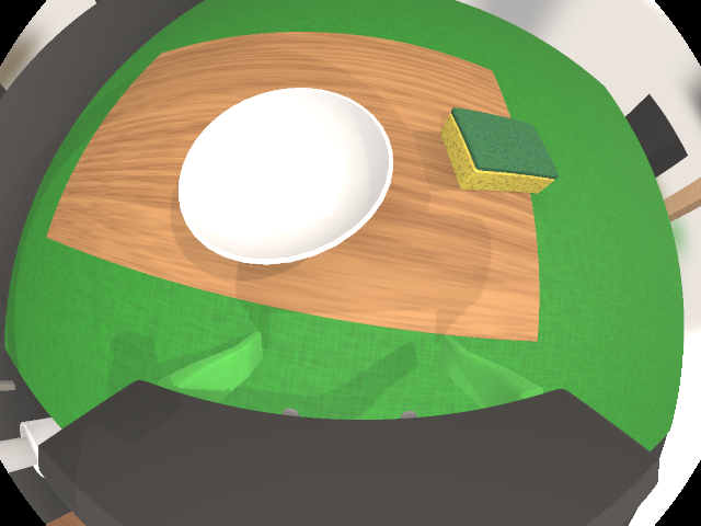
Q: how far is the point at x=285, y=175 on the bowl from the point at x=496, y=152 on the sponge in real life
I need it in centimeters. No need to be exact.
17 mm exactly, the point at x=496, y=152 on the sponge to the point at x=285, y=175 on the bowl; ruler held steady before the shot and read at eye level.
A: About 17 cm, going by the photo. Is 17 mm a typo?
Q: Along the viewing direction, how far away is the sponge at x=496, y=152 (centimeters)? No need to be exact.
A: 16 cm
